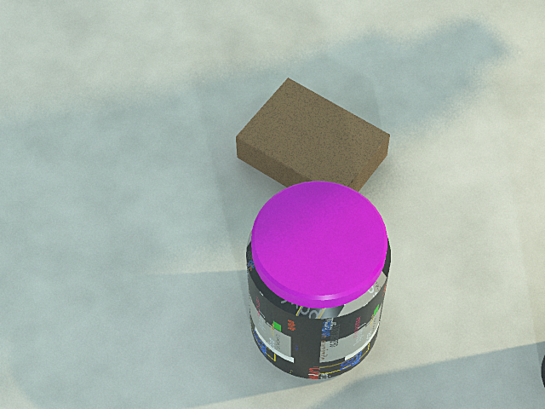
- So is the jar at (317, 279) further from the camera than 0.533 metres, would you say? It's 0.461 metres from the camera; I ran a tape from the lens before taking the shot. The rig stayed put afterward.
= Nope.
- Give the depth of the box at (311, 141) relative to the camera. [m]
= 0.581
